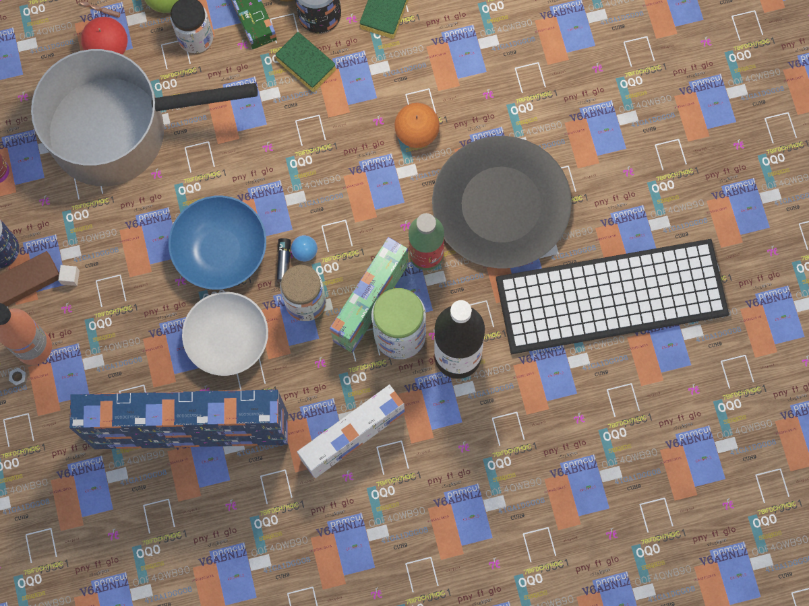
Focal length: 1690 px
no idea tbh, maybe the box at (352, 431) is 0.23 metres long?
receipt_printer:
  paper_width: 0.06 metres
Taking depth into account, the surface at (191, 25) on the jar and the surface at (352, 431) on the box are 0.72 metres apart.
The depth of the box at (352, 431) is 2.61 metres.
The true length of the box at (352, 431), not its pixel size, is 0.18 metres.
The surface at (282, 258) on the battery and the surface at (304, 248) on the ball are 0.04 metres apart.
